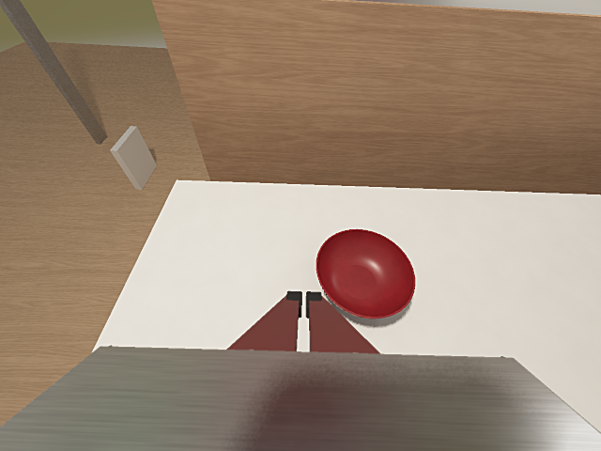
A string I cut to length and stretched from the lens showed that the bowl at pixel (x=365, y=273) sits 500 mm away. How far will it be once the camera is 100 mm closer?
400 mm.
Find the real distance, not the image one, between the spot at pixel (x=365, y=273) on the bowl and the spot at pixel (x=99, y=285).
1642 mm.
